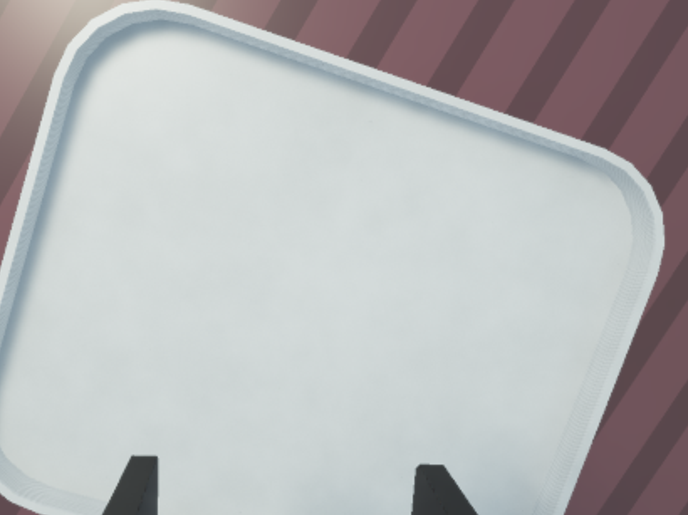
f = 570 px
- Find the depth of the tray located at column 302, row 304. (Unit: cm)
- The tray located at column 302, row 304 sits about 29.4 centimeters away.
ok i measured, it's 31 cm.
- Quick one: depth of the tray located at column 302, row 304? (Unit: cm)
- Using the given value, 31 centimeters.
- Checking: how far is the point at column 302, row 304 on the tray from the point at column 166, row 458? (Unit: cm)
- Straight line: 11.4 centimeters.
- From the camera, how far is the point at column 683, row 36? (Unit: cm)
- 33 centimeters.
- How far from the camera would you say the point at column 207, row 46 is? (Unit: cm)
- 28.3 centimeters.
